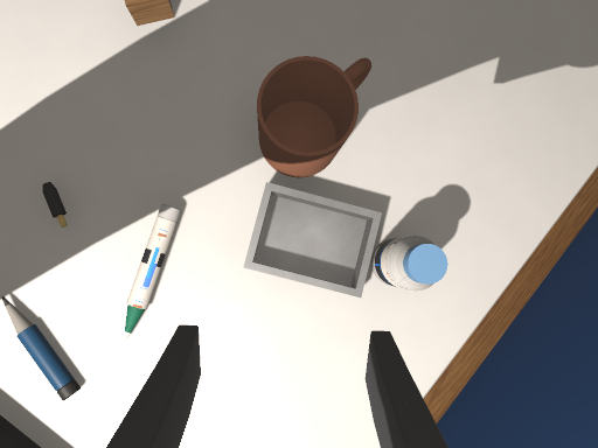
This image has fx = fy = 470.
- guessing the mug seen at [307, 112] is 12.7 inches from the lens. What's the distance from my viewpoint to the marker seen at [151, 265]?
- roughly 15.9 inches
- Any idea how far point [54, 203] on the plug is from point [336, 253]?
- roughly 10 inches
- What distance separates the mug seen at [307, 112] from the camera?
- roughly 17.2 inches
